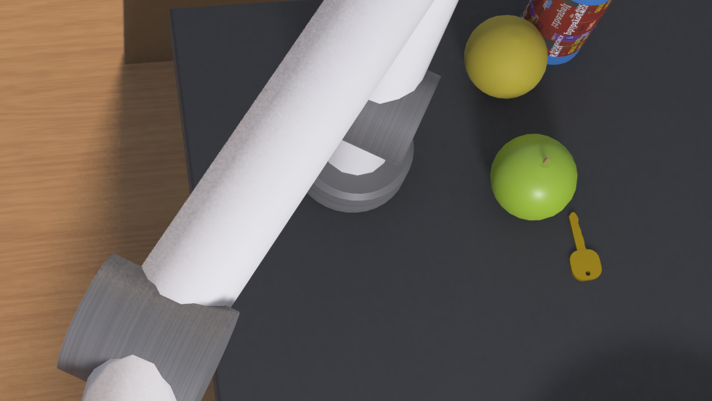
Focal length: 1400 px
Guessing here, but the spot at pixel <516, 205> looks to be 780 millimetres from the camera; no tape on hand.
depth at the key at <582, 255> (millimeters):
1108
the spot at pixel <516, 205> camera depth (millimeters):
1074
